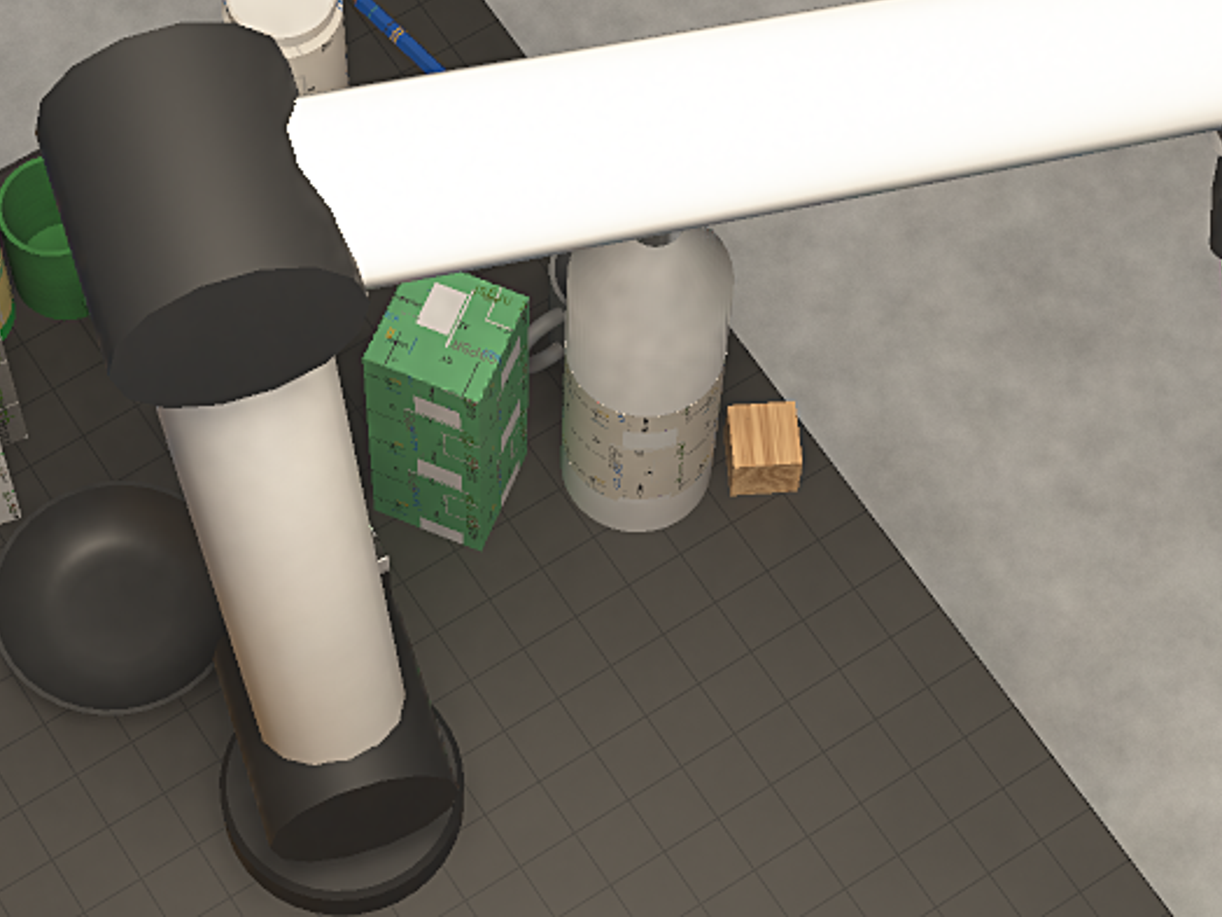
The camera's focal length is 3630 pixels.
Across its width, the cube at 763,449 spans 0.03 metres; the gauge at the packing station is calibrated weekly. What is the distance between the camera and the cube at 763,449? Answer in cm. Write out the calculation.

Real span ≈ 3.0 cm (as stated)
Edge pixels: (727, 450), (799, 446)
Apparent span = sqrt((799 - 727)^2 + (450 - 446)^2) = 72 px
Distance = focal length * real span / apparent span = 3630 * 3.0 / 72 = 151.2 cm
